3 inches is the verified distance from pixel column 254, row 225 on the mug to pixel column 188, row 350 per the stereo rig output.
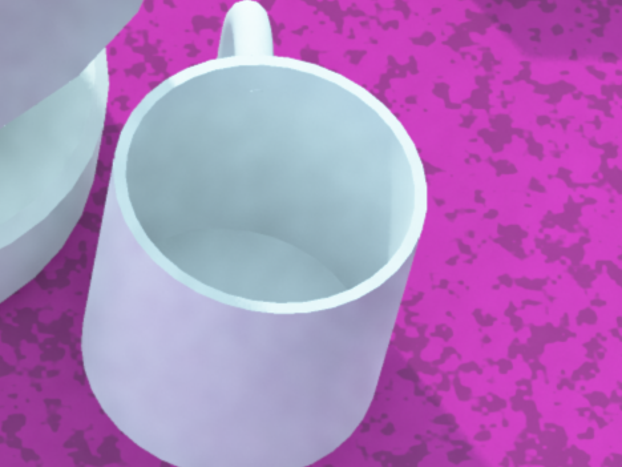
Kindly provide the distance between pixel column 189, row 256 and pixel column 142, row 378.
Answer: 2 inches
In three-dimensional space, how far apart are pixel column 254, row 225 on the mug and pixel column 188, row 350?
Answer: 3 inches
